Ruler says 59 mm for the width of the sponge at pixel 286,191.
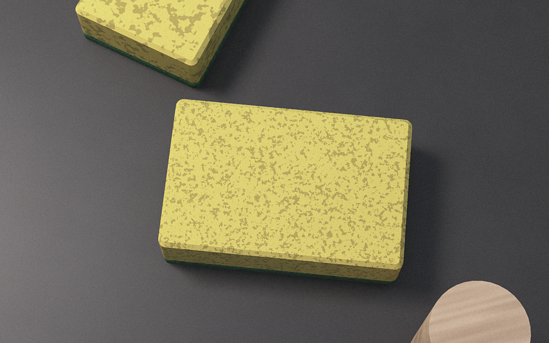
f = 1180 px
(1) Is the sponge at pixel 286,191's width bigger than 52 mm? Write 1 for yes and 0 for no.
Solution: 1
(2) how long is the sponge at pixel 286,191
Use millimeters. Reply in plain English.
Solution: The span of the sponge at pixel 286,191 along its longest direction is 84 mm.
